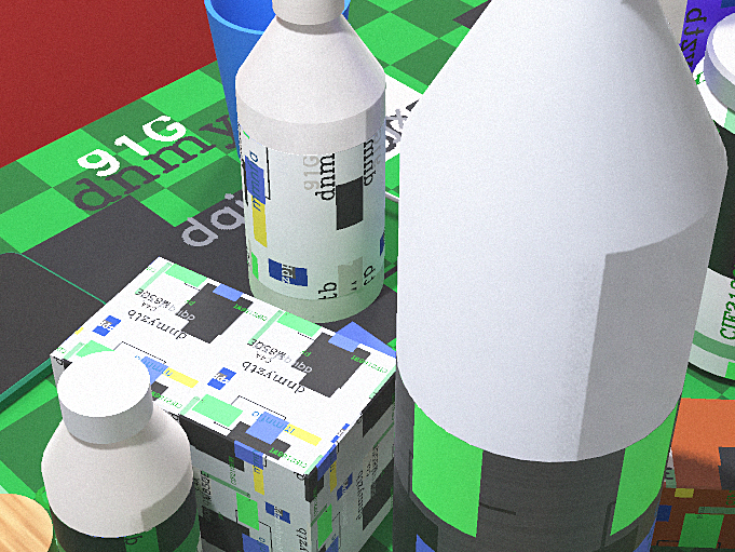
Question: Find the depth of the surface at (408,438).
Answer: Roughly 438mm

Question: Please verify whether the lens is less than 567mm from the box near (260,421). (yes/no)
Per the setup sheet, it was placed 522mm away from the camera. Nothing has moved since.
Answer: Yes

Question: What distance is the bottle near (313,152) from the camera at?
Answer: Roughly 609mm

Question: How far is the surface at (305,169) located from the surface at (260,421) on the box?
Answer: Roughly 135mm

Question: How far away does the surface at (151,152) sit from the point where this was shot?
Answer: Roughly 773mm

